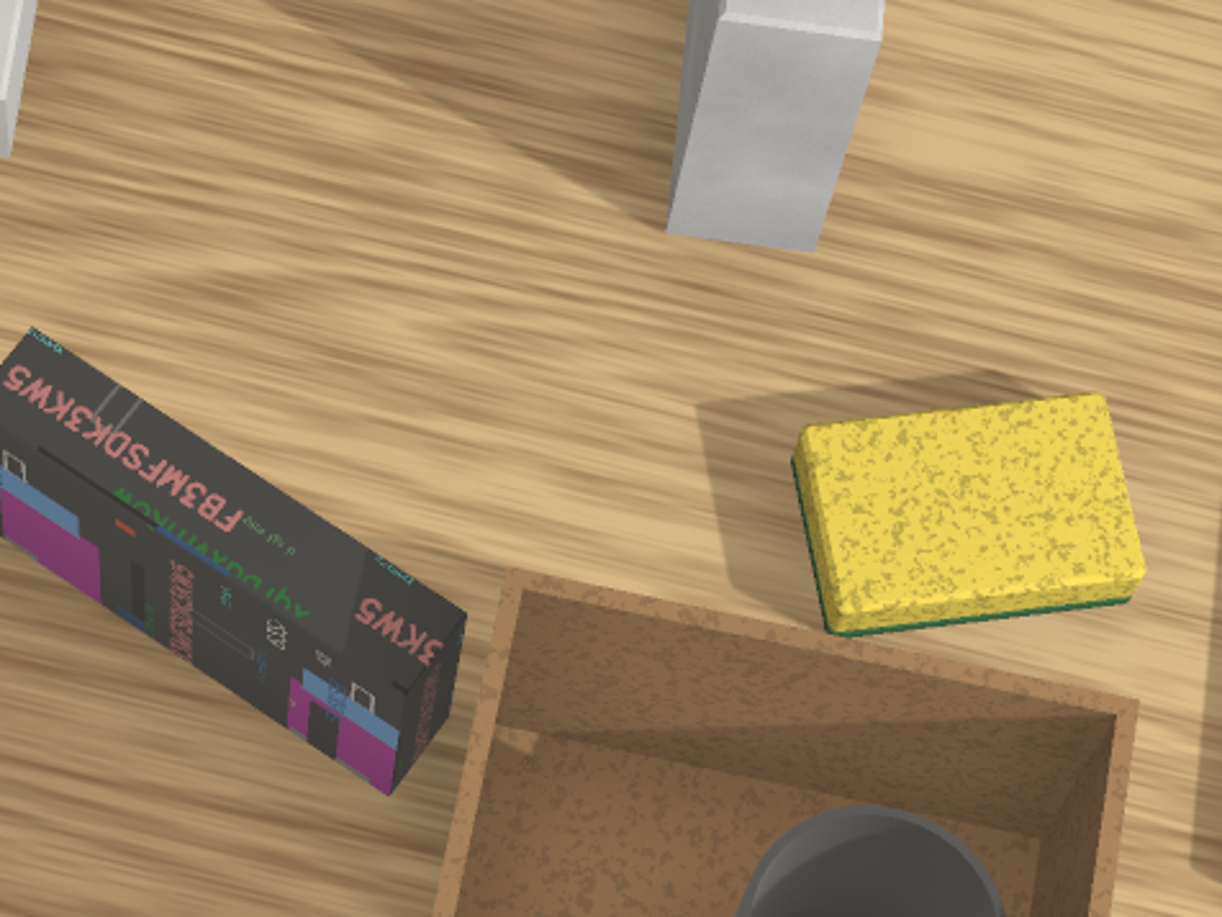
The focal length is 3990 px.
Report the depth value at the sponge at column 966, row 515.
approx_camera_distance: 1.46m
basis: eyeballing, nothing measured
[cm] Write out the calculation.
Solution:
Actual size ≈ 11.2 cm
Edges: (807, 533), (1129, 494)
Apparent size = √((1129 - 807)² + (533 - 494)²) = 324 px
Depth = focal length · actual size / apparent size = 3990 · 11.2 / 324 = 137.9 cm
